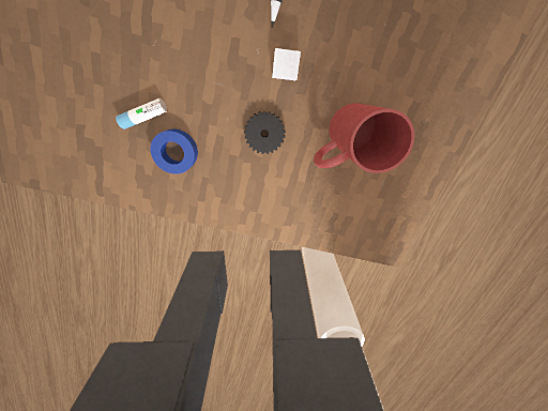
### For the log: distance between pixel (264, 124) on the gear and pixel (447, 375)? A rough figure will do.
264 cm

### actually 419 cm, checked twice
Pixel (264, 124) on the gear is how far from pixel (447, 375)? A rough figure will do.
419 cm

